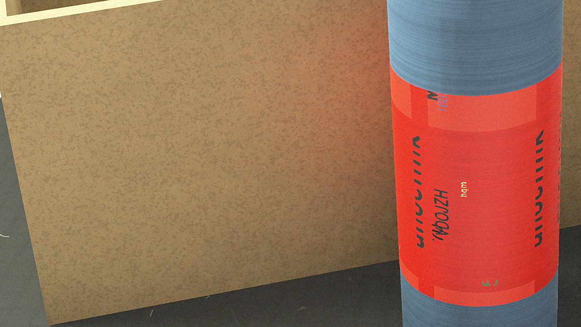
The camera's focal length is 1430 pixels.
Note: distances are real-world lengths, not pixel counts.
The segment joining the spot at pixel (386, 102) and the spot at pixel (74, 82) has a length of 6.1 inches.
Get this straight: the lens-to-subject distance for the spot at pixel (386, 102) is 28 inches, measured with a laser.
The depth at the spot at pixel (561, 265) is 29.3 inches.
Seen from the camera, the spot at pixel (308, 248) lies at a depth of 29.3 inches.
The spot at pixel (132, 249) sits 28.4 inches from the camera.
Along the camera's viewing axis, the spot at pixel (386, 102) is 28 inches out.
